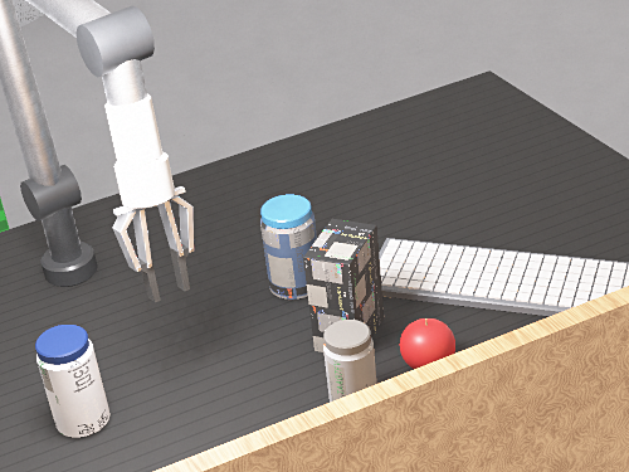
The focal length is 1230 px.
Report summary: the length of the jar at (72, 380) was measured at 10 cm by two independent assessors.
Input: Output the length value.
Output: 10 cm
